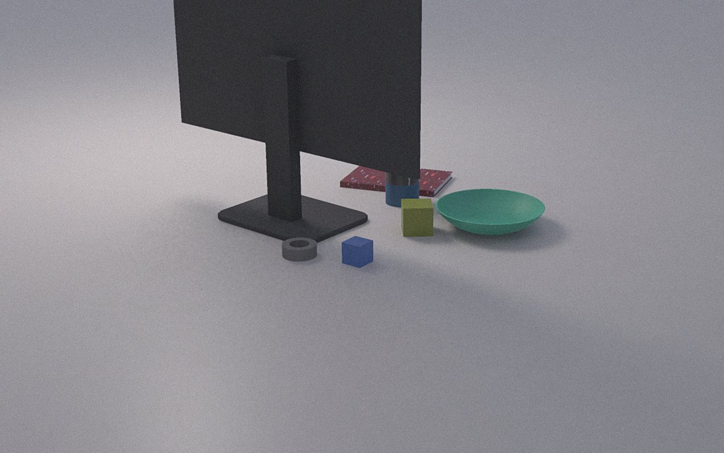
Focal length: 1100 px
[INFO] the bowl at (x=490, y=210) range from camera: 6.2 ft.
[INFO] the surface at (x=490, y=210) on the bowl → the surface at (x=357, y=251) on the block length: 1.1 ft.
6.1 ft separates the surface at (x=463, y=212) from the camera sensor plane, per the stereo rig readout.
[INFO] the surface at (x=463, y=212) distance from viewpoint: 6.1 ft.
